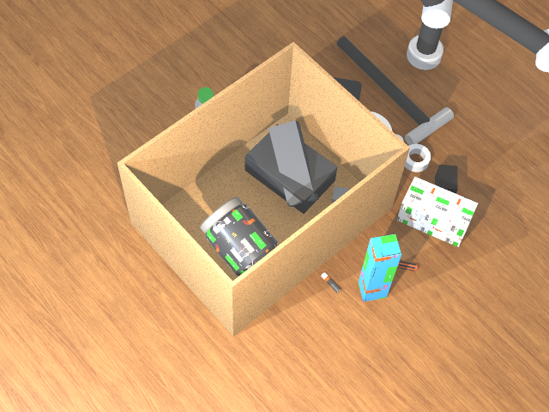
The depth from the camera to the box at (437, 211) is 1.69m.
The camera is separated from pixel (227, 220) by 1.48m.
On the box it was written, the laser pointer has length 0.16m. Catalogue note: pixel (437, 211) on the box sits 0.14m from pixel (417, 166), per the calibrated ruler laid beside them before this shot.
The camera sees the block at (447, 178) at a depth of 1.72m.
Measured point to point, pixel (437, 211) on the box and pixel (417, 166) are 0.14m apart.
